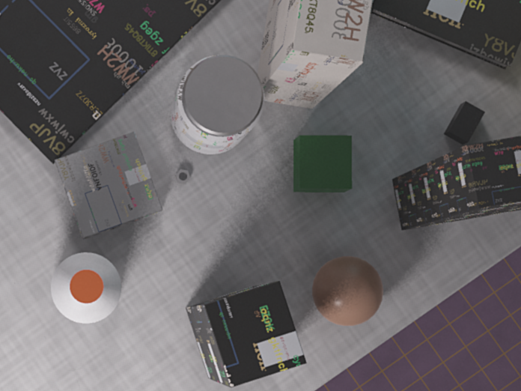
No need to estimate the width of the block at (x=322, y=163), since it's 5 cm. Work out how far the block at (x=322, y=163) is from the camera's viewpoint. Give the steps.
Real size ≈ 5.0 cm (from the question)
Edges: (293, 163), (351, 163)
Size in the image = 351 − 293 = 58 px
Focal length ≈ 1480 px
Distance from the camera = focal length × real size ÷ size in the image = 1480 × 5.0 ÷ 58 = 127.6 cm
